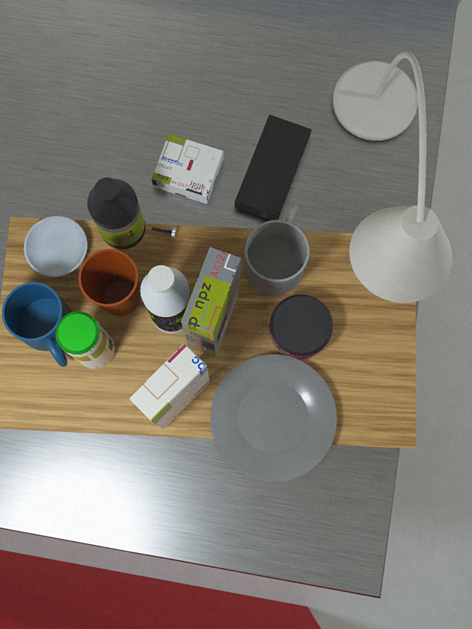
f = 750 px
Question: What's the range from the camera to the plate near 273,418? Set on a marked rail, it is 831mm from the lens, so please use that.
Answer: 831mm

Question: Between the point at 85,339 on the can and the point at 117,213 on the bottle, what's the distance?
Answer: 139mm

